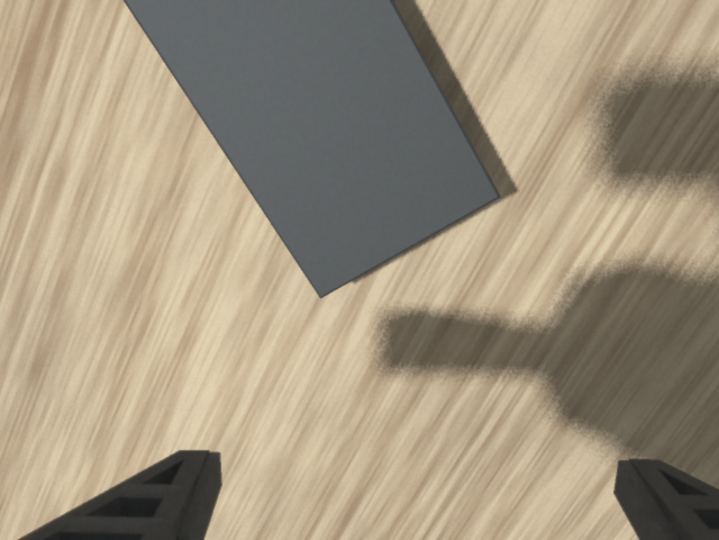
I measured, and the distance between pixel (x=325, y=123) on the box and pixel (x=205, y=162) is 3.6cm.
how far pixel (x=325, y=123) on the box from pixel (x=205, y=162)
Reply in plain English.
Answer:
Measured point to point, pixel (x=325, y=123) on the box and pixel (x=205, y=162) are 3.6cm apart.
